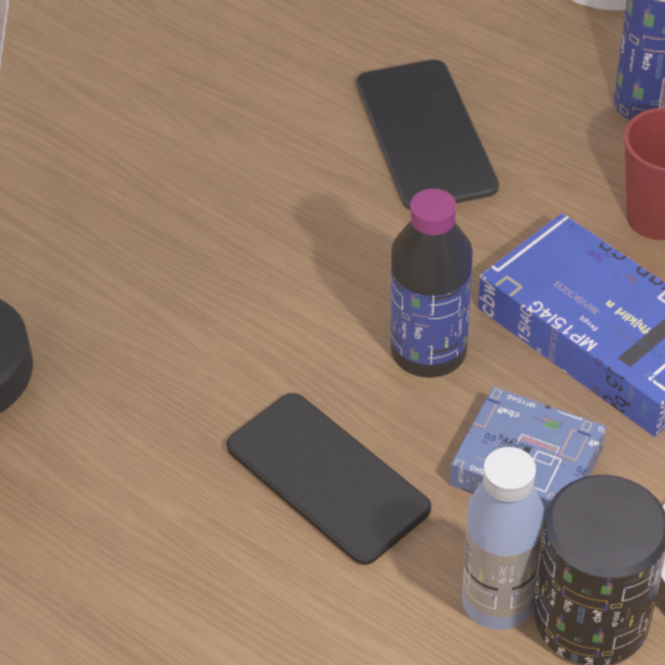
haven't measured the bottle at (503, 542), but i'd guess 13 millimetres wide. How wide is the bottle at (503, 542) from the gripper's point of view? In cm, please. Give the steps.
Distance from the camera ≈ 108.1 cm
Opposite edges: (465, 535), (539, 541)
Apparent size = √((539 − 465)² + (541 − 535)²) = 74 px
Focal length ≈ 1790 px
True size = distance from the camera × apparent size ÷ focal length = 108.1 × 74 ÷ 1790 = 4.5 cm
